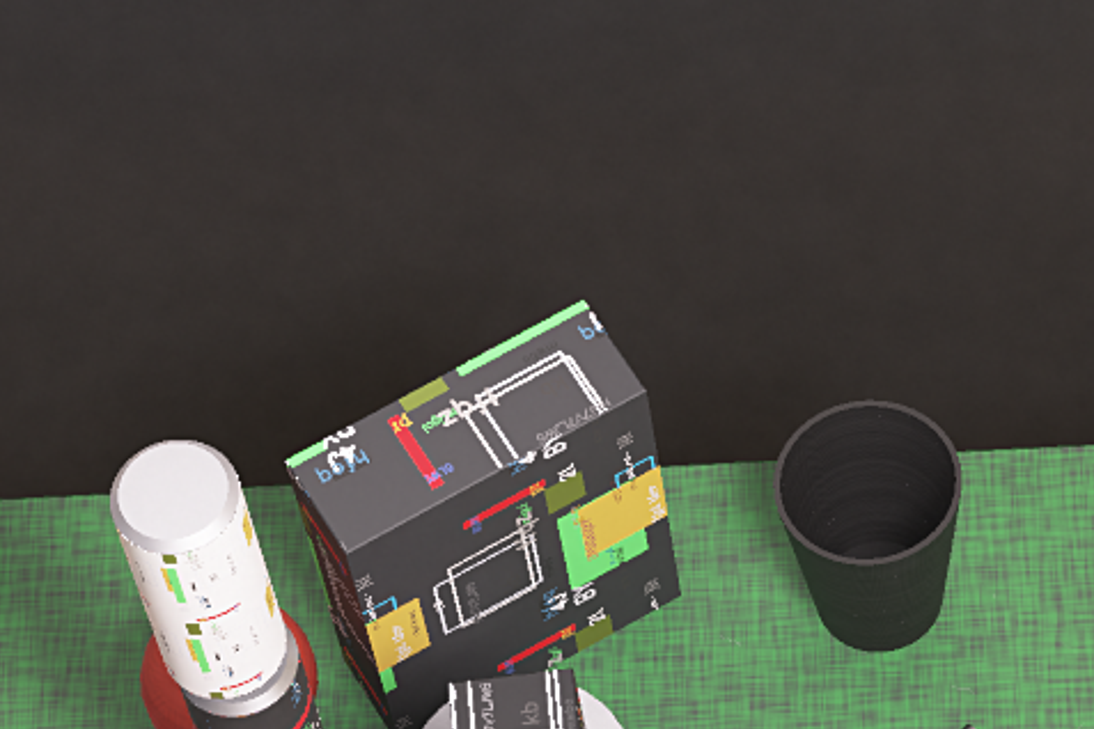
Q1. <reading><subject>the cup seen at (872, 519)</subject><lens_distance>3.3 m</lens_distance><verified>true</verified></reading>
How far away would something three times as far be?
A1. That comes to 9.9 m.

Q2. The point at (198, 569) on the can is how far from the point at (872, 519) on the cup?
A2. 0.64 m

